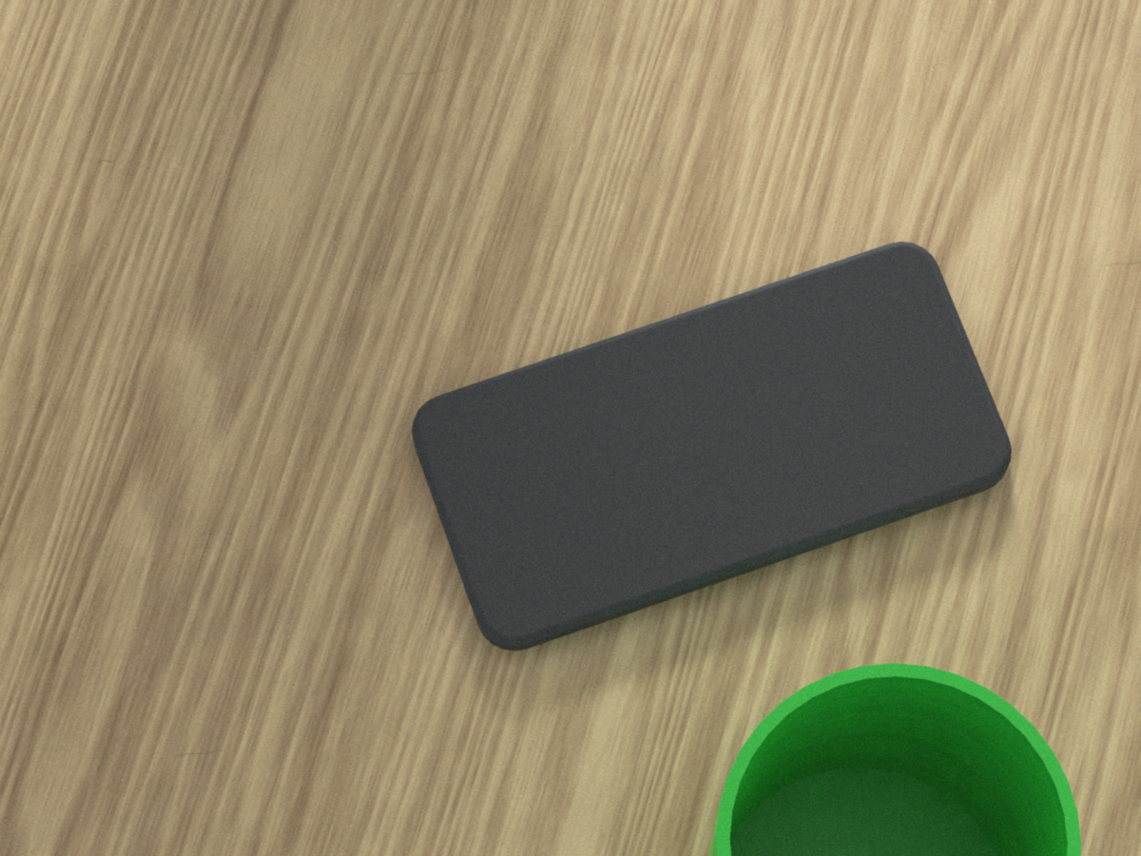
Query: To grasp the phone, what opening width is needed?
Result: ~70 millimeters
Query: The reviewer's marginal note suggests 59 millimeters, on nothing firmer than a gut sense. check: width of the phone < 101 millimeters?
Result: Yes
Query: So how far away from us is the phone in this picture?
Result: ~870 millimeters
